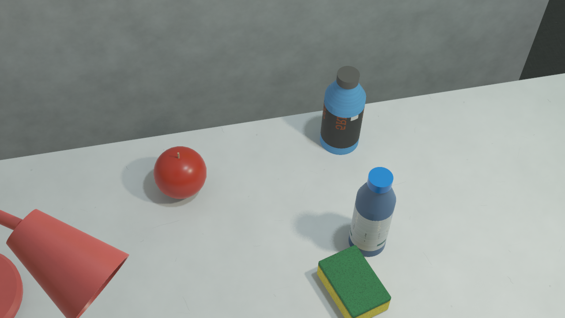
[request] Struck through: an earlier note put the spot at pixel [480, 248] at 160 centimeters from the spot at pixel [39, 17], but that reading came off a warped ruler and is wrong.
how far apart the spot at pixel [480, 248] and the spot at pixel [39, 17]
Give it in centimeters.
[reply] 84 centimeters
